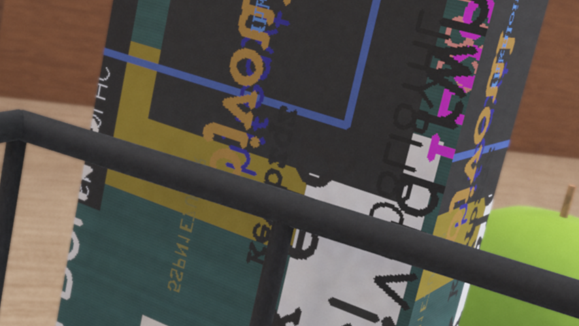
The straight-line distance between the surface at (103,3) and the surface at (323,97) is 145 inches.
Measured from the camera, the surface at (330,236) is 7 inches away.
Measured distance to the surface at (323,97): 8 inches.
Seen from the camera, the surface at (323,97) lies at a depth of 8 inches.
